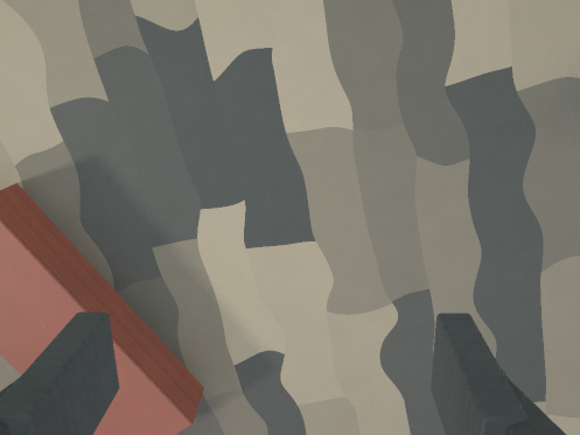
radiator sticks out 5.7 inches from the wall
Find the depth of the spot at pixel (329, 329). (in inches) 8.7 inches
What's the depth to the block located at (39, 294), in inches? 7.7 inches
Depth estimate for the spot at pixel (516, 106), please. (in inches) 7.5 inches
